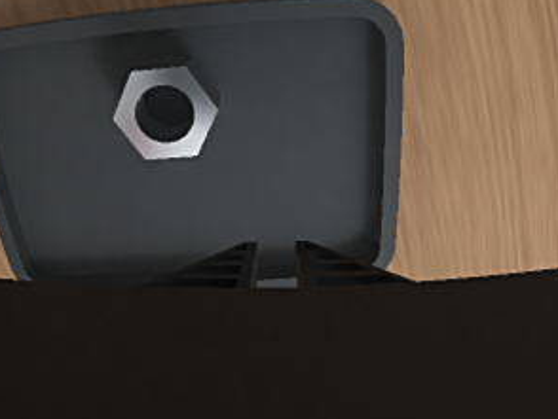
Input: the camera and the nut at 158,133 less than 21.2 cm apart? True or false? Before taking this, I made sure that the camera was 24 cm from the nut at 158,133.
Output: False
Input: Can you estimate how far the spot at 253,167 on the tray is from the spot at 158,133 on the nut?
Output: 5.4 cm
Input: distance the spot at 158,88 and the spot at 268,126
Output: 5.9 cm
